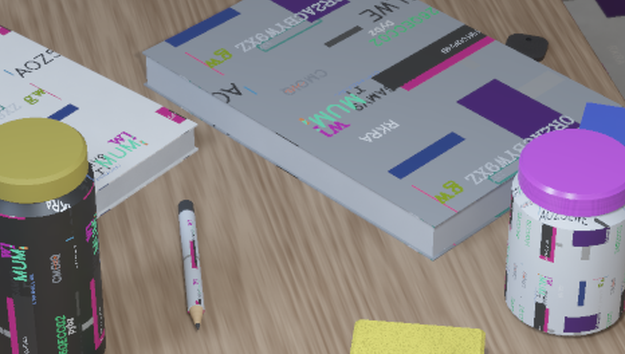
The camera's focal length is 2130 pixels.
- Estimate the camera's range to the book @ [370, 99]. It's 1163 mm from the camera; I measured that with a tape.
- 1163 mm
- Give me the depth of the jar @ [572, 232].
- 995 mm
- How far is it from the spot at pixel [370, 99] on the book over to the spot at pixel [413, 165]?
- 64 mm
